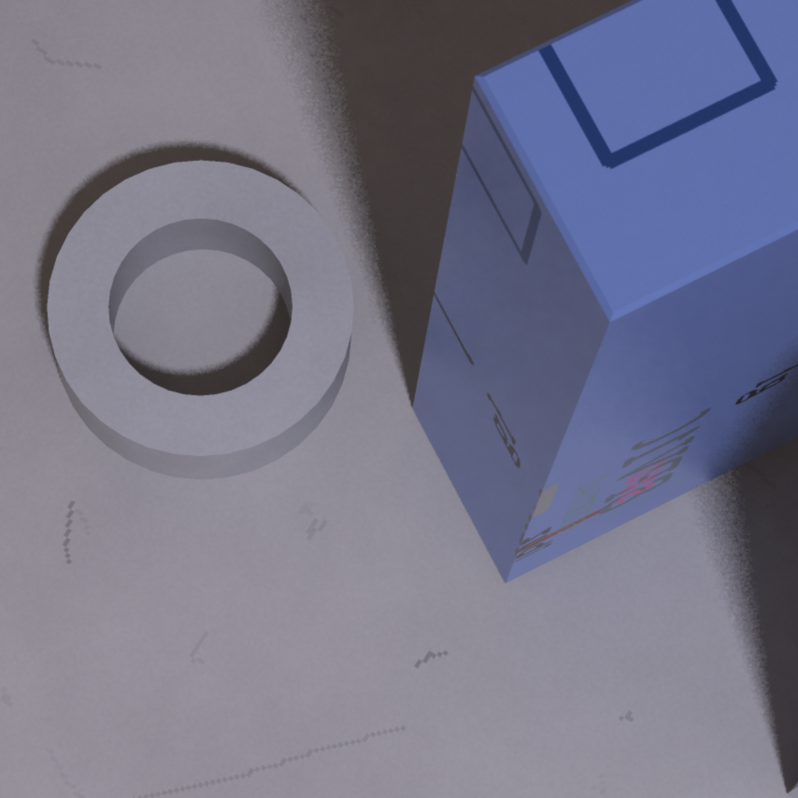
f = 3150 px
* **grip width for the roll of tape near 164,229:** 5.3 centimetres.
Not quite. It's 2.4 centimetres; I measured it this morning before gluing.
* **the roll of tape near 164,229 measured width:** 2.4 centimetres.
